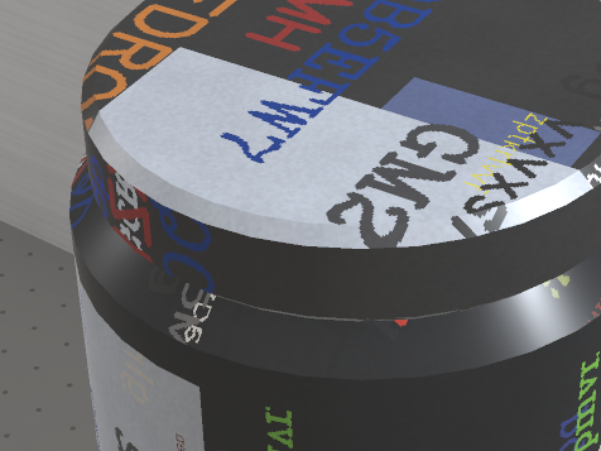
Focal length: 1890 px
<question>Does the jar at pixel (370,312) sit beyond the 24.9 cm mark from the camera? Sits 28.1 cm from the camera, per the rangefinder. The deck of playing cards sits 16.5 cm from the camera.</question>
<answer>yes</answer>
